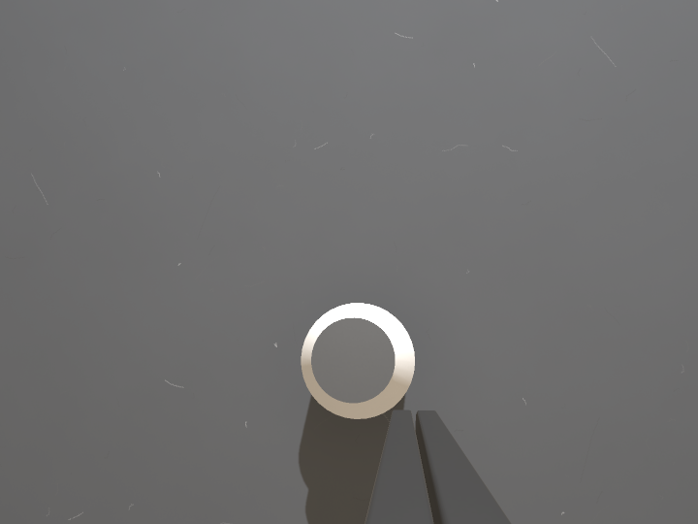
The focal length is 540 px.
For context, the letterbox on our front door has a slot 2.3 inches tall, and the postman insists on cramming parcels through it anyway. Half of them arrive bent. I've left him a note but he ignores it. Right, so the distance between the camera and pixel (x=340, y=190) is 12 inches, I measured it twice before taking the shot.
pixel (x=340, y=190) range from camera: 12 inches
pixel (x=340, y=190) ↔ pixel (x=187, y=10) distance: 6 inches
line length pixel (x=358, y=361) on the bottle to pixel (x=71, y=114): 9.9 inches
